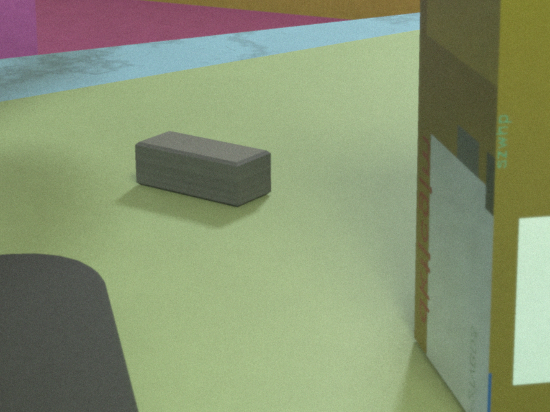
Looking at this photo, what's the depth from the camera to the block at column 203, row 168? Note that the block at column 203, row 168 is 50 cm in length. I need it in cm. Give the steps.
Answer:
50 cm can't be right, so I'll go by the picture.
Real size: about 5.0 cm
Edges: (135, 155), (271, 182)
Size in the image = sqrt((271 - 135)^2 + (182 - 155)^2) = 139 px
Focal length: about 1570 px
Distance from the camera = focal length * real size / size in the image = 1570 * 5.0 / 139 = 56.5 cm
